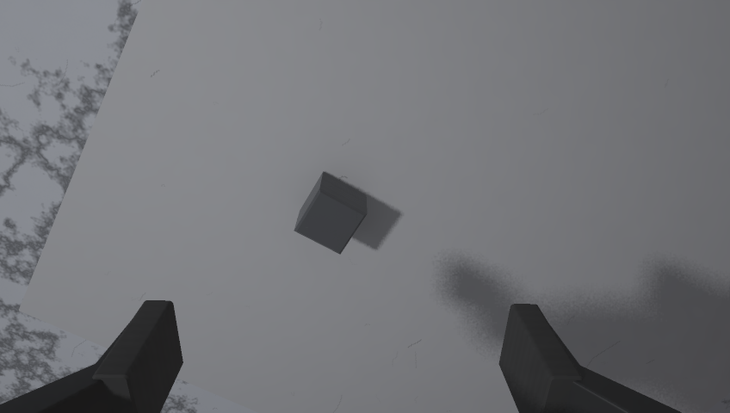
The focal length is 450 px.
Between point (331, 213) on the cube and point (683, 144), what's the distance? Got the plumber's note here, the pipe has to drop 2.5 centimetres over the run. A straight line from point (331, 213) on the cube to point (683, 144) would be 20 centimetres long.
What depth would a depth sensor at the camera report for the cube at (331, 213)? In camera coordinates, the cube at (331, 213) has a depth of 23.7 centimetres.
